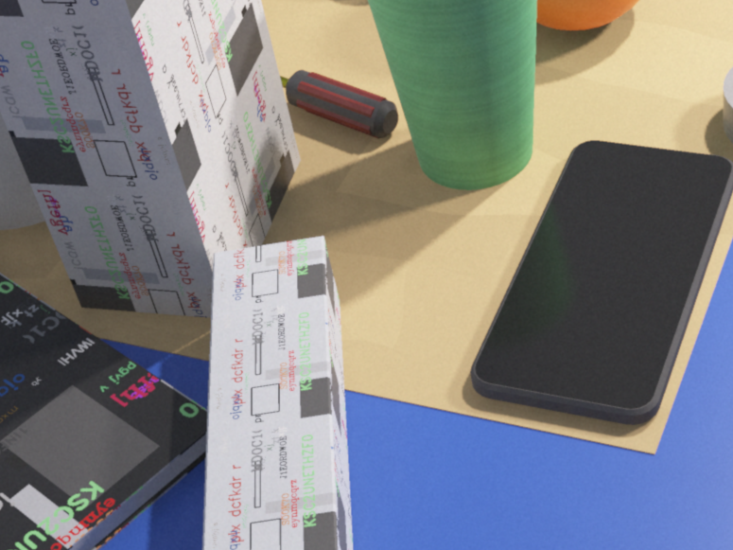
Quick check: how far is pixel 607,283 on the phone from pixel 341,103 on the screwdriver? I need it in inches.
6.5

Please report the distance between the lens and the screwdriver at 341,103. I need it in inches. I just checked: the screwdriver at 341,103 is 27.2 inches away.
27.2

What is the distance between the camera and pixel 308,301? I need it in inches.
22.3

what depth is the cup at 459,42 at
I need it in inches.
23.3

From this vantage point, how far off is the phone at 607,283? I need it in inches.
23.2

